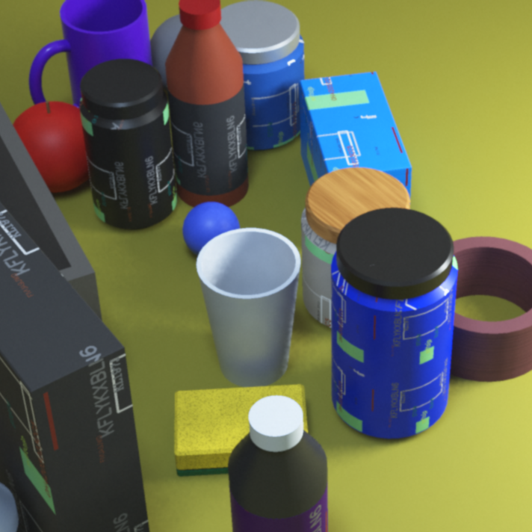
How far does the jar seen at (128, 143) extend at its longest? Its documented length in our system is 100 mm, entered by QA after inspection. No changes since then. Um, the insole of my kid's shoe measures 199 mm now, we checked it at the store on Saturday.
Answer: 100 mm
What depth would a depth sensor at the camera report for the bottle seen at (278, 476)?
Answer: 648 mm
